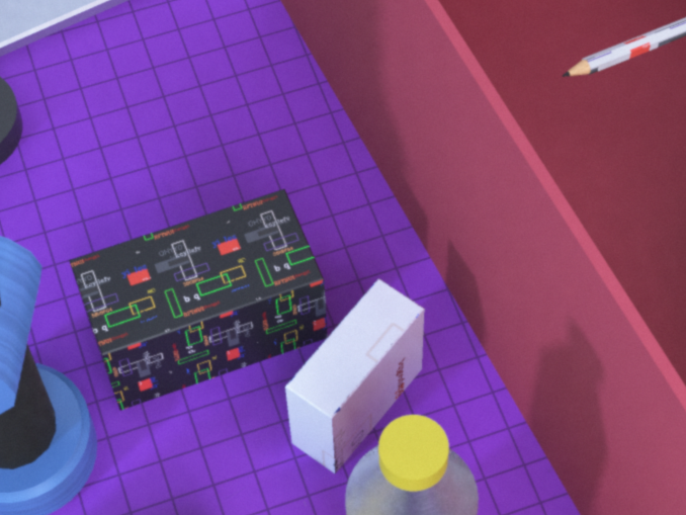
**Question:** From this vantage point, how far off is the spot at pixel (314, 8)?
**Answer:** The z-distance from the camera to the spot at pixel (314, 8) is 101.7 cm.

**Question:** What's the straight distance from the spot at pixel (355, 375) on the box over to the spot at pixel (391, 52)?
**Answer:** Going straight from the spot at pixel (355, 375) on the box to the spot at pixel (391, 52) covers 17.2 cm.

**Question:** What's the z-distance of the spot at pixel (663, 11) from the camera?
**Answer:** The distance between the lens and the spot at pixel (663, 11) is 107.7 cm.

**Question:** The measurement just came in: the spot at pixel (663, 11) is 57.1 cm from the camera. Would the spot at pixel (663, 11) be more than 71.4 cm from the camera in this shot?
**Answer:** No

